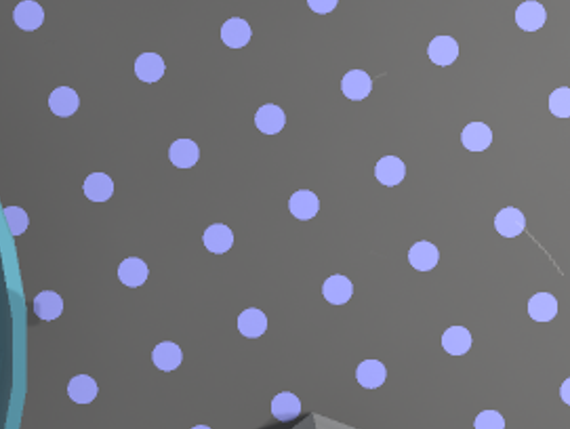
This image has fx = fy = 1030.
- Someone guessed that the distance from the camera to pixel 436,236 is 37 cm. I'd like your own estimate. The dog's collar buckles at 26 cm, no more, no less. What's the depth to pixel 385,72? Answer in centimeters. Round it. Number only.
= 27
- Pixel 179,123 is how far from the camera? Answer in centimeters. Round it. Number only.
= 27
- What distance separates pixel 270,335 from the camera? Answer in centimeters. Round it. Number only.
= 28
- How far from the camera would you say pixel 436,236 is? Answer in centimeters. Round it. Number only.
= 28
